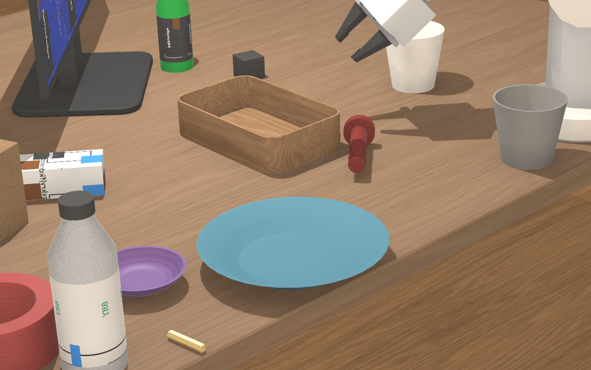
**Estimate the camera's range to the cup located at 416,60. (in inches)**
About 66.1 inches

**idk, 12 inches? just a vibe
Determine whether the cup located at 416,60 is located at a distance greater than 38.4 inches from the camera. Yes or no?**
Yes

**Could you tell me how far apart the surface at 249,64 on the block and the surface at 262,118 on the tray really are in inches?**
About 5.6 inches

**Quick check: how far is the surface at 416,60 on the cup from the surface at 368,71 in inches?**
About 4.8 inches

